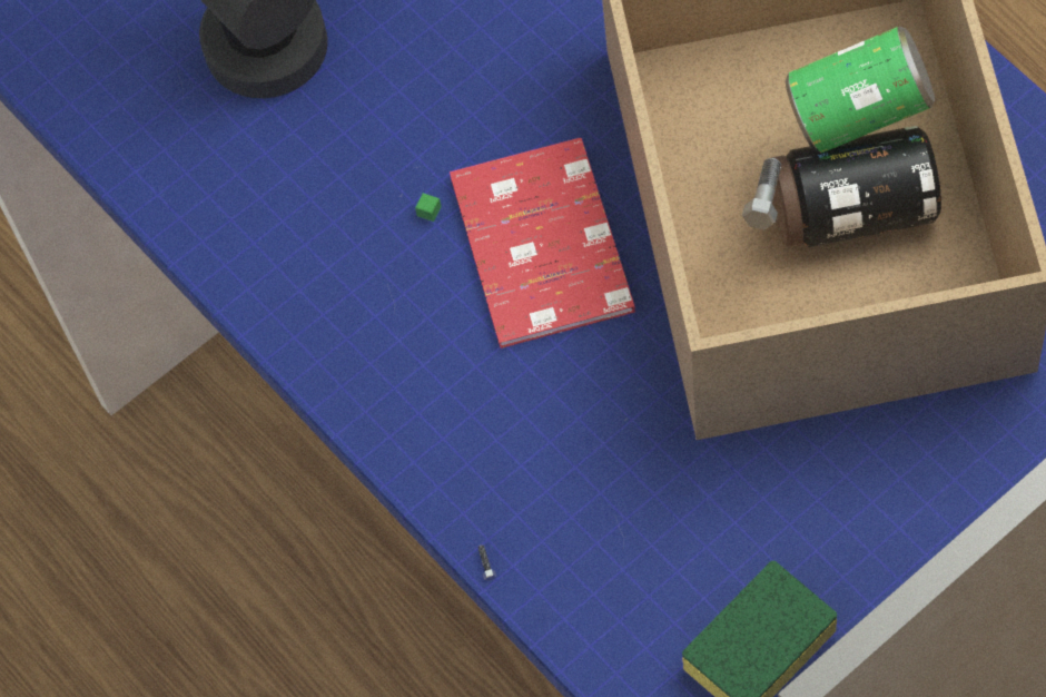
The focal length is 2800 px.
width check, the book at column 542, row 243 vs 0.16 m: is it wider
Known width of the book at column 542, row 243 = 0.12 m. no
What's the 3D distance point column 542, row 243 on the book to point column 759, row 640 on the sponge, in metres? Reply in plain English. Point column 542, row 243 on the book and point column 759, row 640 on the sponge are 0.42 m apart.
